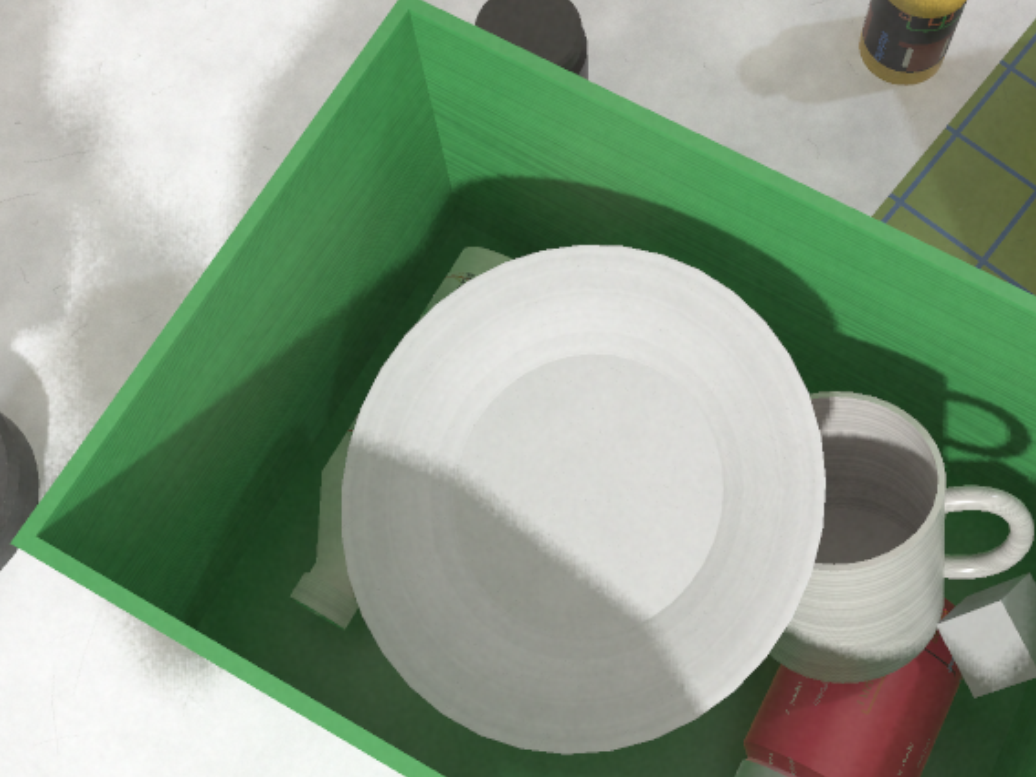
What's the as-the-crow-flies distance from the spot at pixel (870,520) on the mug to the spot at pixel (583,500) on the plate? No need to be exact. 6 inches
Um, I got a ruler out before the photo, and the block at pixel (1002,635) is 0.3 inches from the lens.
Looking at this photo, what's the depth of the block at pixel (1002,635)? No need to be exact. Roughly 25 inches. The 0.3 inches figure must have the wrong number or unit.
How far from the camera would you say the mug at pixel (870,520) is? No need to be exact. 27 inches
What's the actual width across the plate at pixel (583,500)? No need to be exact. 8 inches
